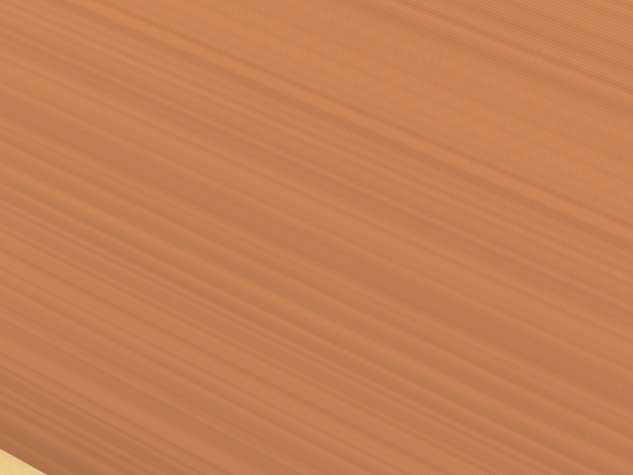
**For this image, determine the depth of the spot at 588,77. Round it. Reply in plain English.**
Roughly 12 inches from the viewpoint.

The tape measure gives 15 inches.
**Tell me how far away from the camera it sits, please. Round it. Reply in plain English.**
Based on your figure, 15 inches.

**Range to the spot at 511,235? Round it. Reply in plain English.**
The depth is 17 inches.

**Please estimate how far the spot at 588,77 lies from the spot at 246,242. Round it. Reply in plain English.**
I get 5 inches.

